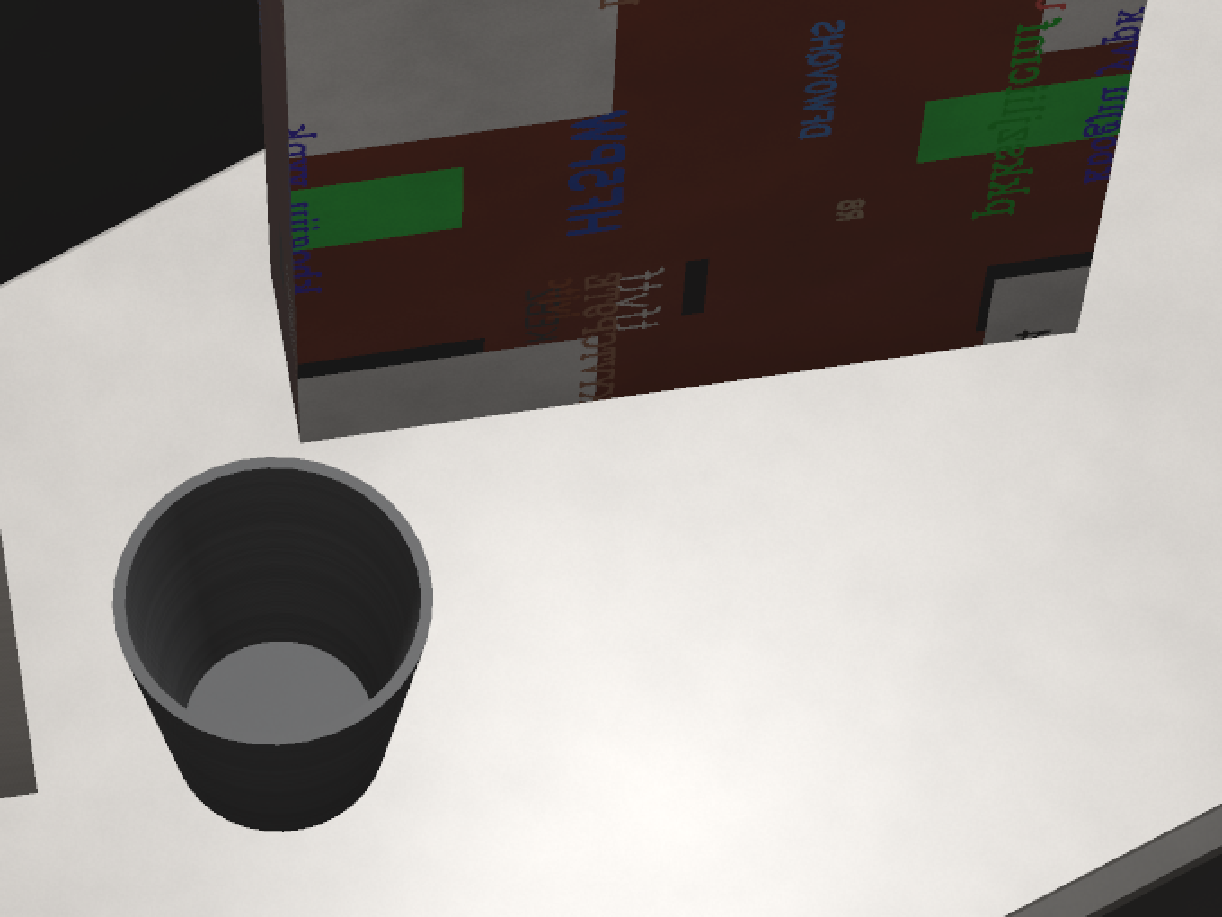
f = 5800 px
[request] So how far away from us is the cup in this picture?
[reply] 1.46 m.
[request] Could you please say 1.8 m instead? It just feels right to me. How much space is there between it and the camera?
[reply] 1.46 m.
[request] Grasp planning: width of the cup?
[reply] 0.08 m.
